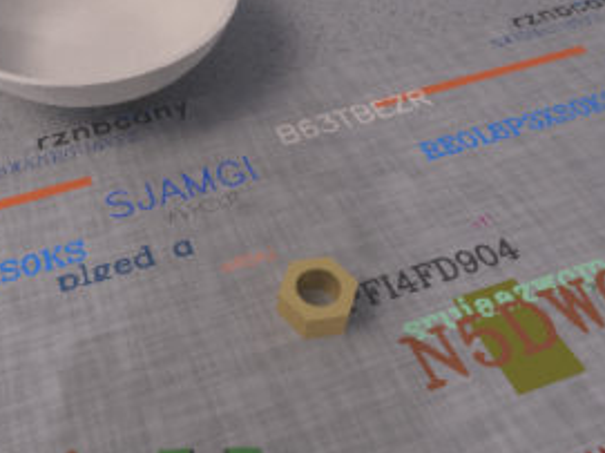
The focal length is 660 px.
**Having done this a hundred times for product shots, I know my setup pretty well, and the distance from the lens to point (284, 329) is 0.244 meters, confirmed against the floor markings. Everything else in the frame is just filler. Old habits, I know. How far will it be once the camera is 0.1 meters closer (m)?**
Going by the figure you gave, it's 0.144 meters.

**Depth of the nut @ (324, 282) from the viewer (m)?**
The camera is 0.251 meters from the nut @ (324, 282).

